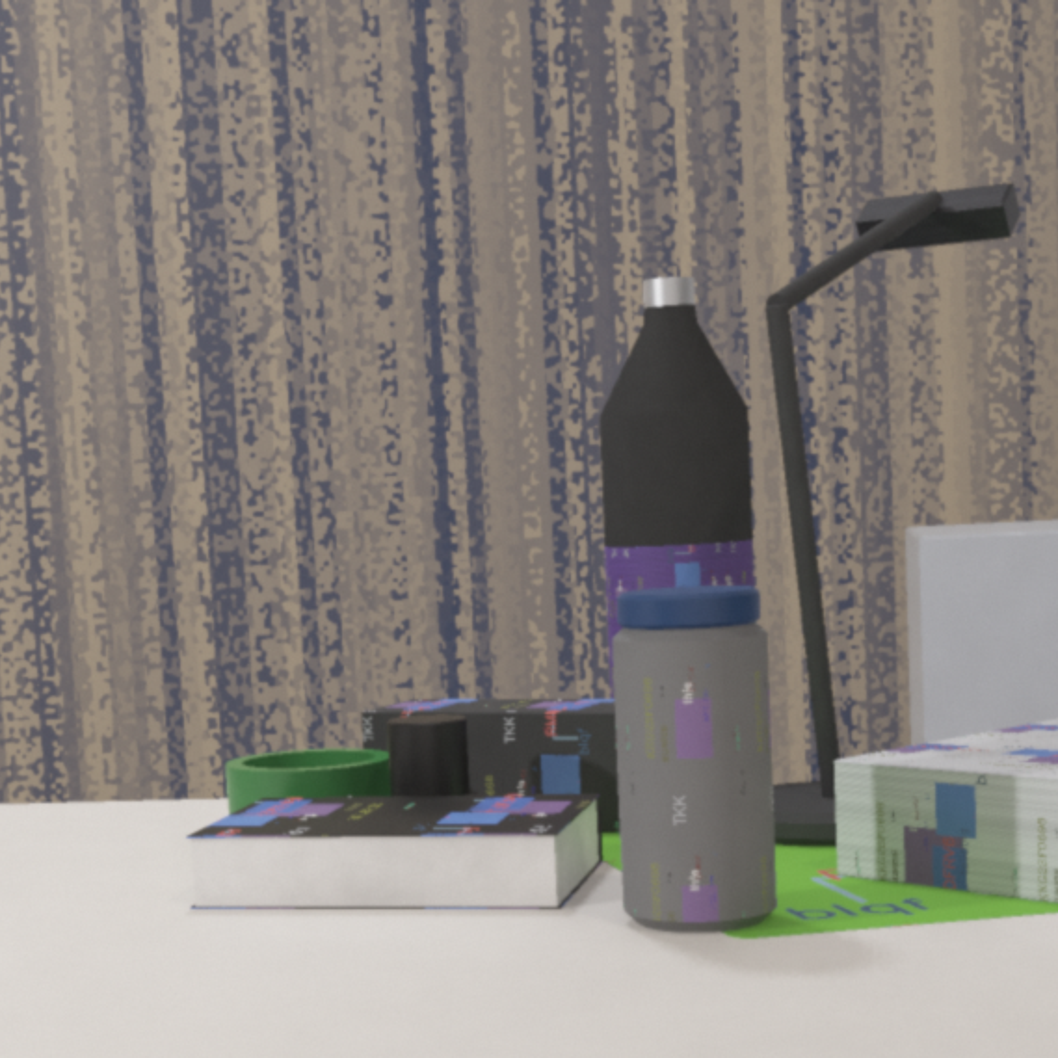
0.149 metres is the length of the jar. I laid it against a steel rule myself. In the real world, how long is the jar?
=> 0.149 metres
